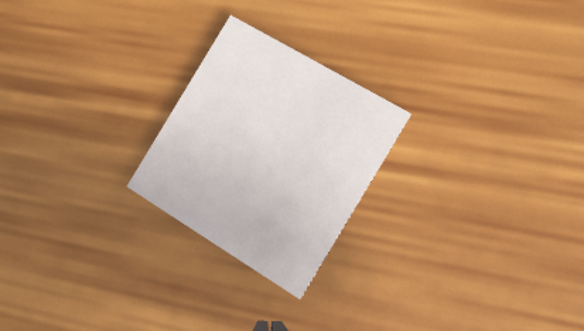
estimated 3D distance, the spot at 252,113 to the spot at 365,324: 2.6 in.
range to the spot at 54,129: 8.5 in.
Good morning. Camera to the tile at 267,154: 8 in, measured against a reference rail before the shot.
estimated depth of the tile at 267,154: 8 in.
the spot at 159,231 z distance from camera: 8.3 in.
